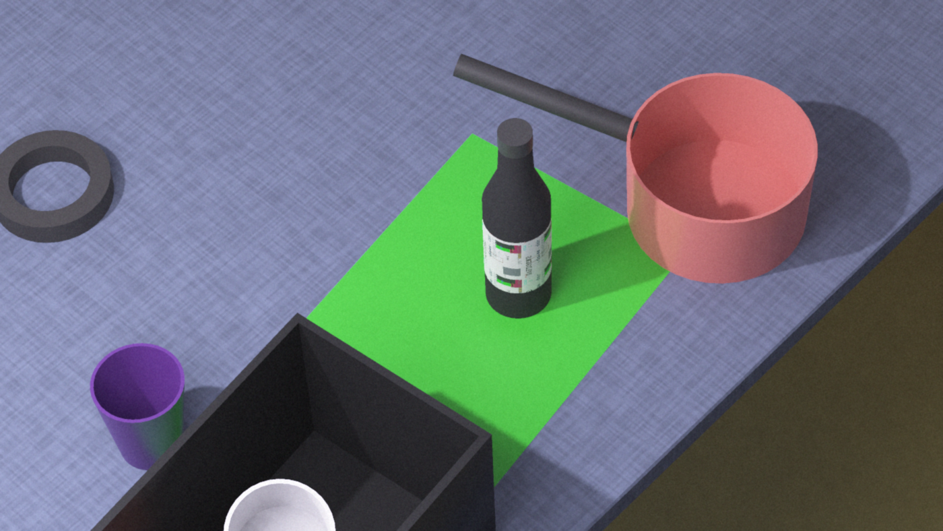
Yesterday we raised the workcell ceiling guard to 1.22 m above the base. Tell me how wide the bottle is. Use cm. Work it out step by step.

Distance ≈ 226.1 cm
Opposite edges: (482, 219), (551, 217)
Apparent size = √((551 − 482)² + (219 − 217)²) = 69 px
Focal length ≈ 2630 px
Actual size = distance × apparent size ÷ focal length = 226.1 × 69 ÷ 2630 = 5.9 cm
